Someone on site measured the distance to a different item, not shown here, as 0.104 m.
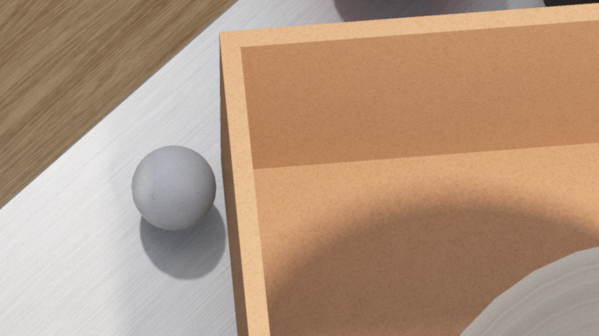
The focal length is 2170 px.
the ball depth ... 0.998 m
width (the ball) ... 0.039 m
